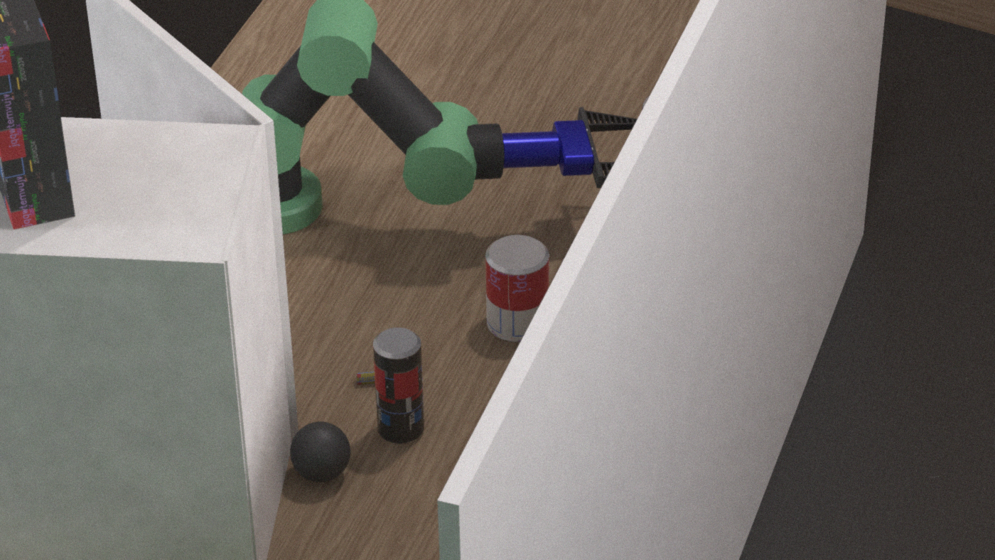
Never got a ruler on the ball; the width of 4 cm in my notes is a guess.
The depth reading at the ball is 278 cm.
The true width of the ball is 7 cm.
